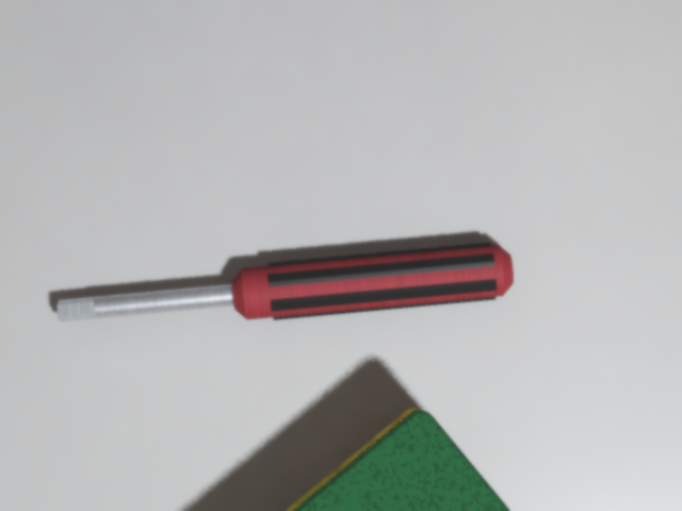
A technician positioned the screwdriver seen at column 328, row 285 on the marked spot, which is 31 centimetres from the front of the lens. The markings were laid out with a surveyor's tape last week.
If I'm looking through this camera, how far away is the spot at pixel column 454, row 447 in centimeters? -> 29 centimetres.
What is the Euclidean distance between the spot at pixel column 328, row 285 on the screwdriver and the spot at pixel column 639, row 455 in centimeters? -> 7 centimetres.
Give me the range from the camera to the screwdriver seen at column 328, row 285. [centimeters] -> 31 centimetres.
